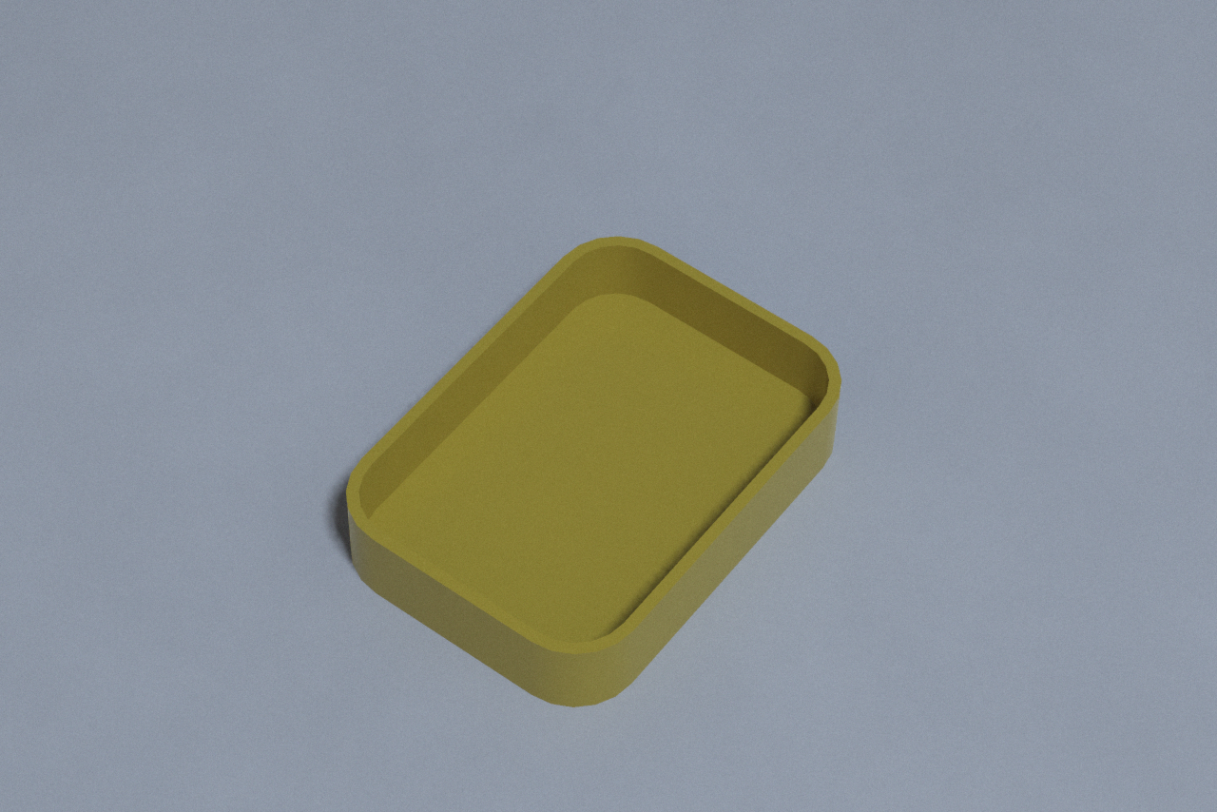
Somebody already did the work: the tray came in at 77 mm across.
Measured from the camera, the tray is 519 mm away.
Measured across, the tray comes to 77 mm.
